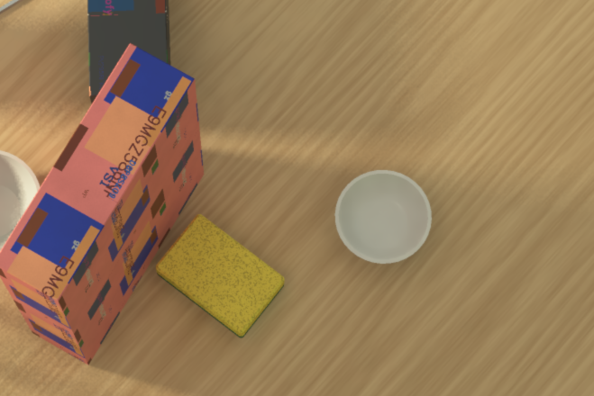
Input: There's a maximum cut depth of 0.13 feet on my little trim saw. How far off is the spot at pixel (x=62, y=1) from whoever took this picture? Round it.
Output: About 6 feet
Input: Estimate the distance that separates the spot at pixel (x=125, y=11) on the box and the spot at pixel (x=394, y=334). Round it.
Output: About 1 foot
